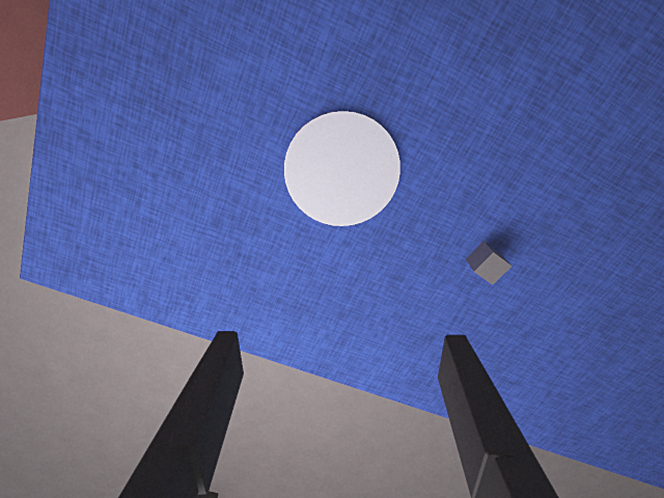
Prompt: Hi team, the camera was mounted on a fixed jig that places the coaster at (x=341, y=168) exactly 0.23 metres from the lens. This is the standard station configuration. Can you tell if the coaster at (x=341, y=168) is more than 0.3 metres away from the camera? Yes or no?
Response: no

